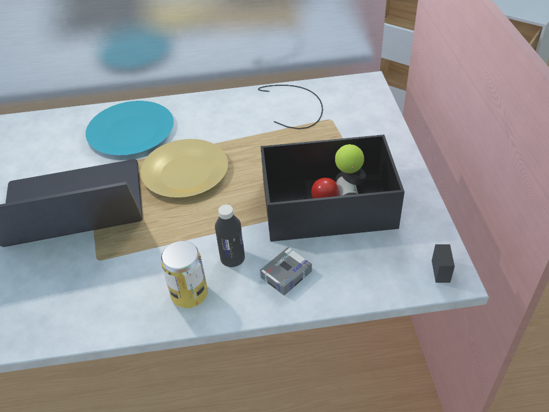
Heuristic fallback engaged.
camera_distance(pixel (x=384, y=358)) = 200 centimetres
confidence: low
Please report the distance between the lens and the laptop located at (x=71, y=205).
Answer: 127 centimetres or so.
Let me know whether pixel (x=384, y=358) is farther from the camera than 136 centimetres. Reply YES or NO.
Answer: YES
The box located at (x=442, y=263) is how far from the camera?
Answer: 123 centimetres, roughly.
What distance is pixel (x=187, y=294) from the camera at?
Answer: About 121 centimetres.
